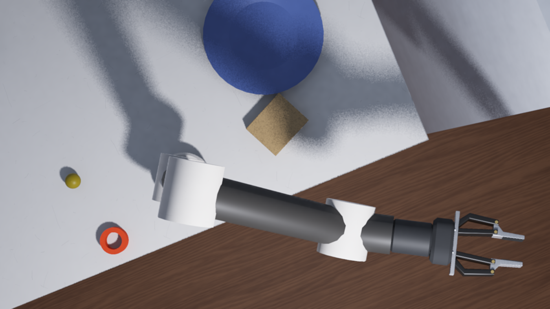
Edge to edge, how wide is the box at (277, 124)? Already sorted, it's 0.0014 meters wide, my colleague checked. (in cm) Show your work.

0.0014 meters can't be right, so I'll go by the picture.
Depth ~ 146.6 cm
Endpoints: (260, 142), (293, 106)
Span in pixels = sqrt((293 - 260)**2 + (142 - 106)**2) = 49 px
Focal length ~ 790 px
True span = depth * span in pixels / focal length = 146.6 * 49 / 790 = 9.1 cm
